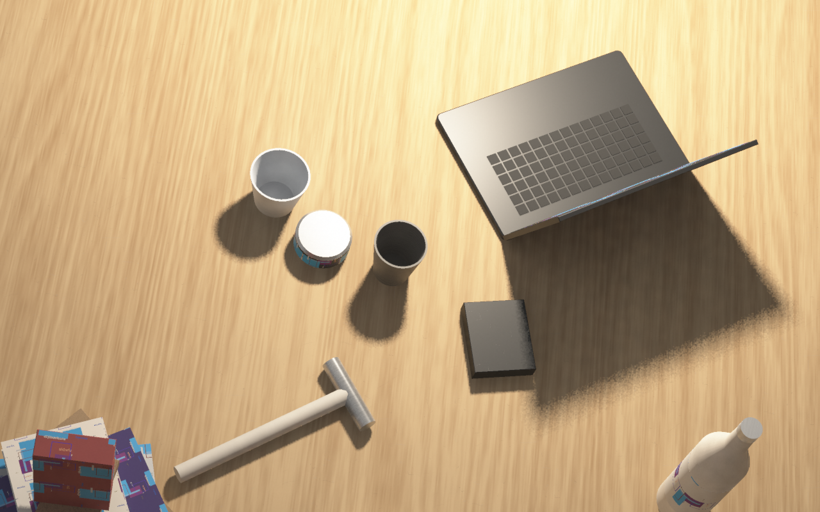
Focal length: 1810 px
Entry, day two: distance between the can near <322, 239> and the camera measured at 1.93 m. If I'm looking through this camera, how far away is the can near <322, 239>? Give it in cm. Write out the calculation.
Distance from the camera = 193.0 cm (from the question)
No estimate is needed, so the answer is 193.0 cm.
